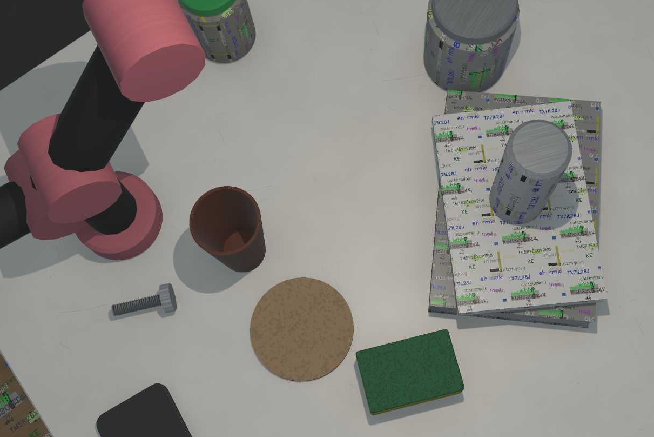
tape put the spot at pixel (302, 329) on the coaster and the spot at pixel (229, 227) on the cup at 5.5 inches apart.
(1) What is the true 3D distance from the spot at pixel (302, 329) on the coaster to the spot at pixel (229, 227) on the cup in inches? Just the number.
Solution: 5.5
